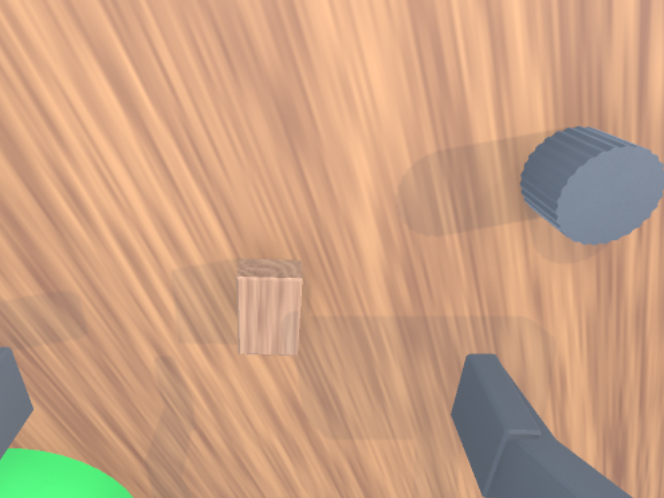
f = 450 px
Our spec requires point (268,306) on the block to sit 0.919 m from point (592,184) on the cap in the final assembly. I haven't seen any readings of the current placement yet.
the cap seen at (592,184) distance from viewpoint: 0.119 m
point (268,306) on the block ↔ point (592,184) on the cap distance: 0.093 m
